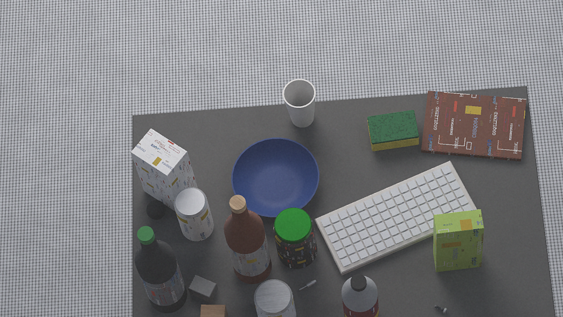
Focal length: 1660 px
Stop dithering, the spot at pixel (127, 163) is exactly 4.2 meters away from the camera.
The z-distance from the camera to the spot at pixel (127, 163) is 4.2 meters.
